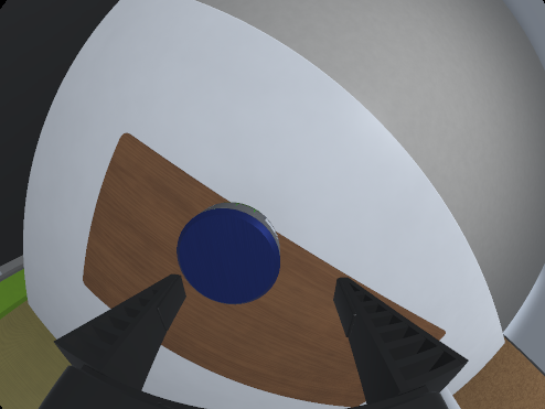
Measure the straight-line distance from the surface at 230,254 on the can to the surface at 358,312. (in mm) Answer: 102 mm
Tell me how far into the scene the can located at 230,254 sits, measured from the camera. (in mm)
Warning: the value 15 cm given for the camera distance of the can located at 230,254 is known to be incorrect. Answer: 152 mm
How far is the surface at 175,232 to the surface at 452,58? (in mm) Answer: 1965 mm
